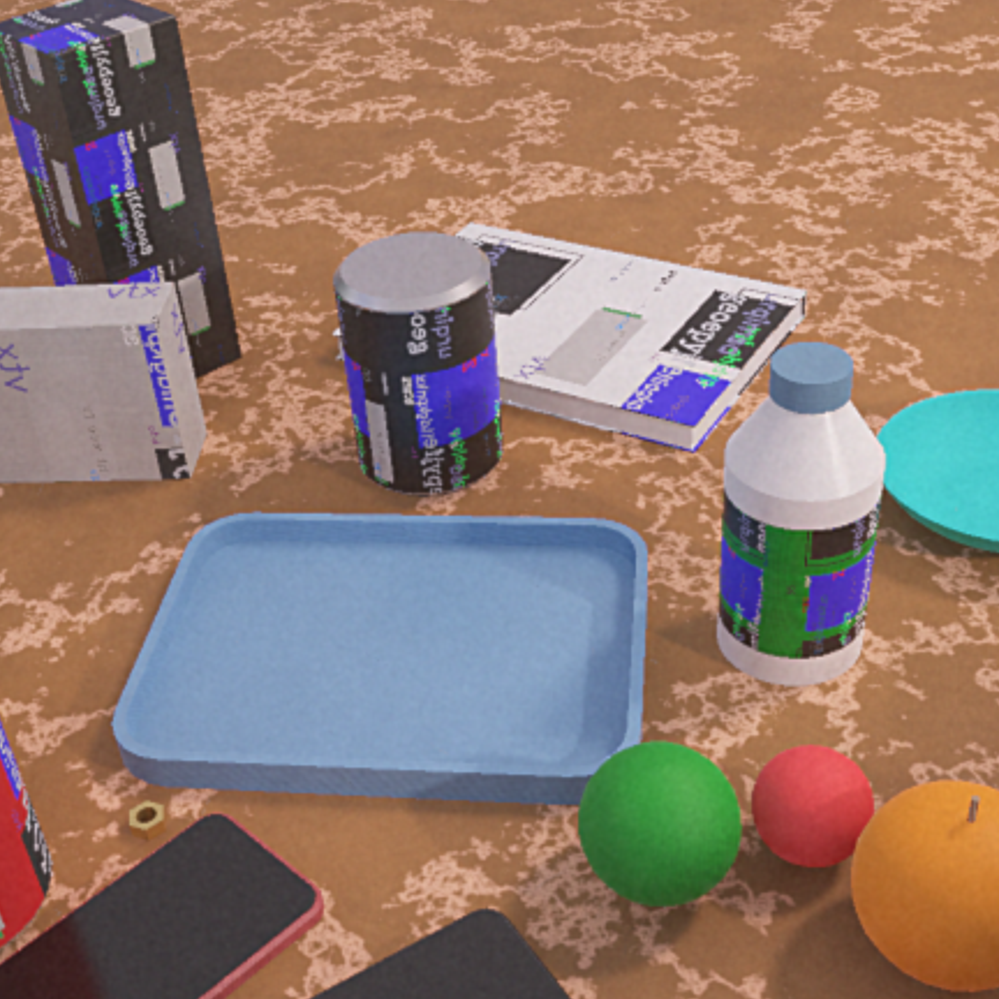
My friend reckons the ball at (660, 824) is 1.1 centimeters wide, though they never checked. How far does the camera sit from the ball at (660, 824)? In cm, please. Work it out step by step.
Real size ~ 5.4 cm
Edge pixels: (579, 824), (741, 824)
Apparent size = 741 - 579 = 162 px
Focal length ~ 1460 px
Distance = focal length * real size / apparent size = 1460 * 5.4 / 162 = 48.7 cm
